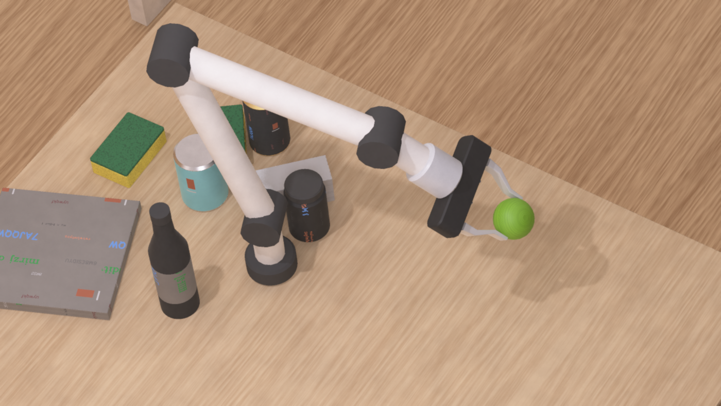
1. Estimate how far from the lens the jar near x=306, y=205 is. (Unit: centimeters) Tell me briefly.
Roughly 344 cm.
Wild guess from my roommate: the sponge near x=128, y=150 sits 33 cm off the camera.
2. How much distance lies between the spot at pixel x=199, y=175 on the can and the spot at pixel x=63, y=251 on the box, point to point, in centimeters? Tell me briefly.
Close to 24 cm.
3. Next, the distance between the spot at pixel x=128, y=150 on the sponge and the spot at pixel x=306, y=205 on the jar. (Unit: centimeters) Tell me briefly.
roughly 34 cm
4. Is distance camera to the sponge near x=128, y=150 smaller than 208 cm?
no
